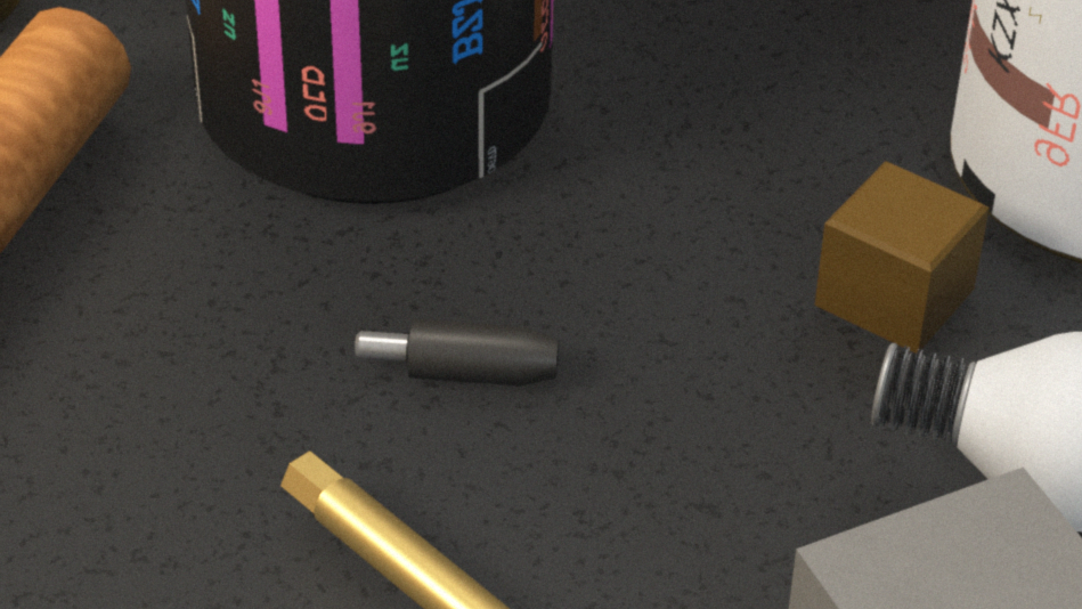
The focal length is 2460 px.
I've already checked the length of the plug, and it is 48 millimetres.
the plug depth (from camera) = 574 millimetres
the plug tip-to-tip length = 48 millimetres
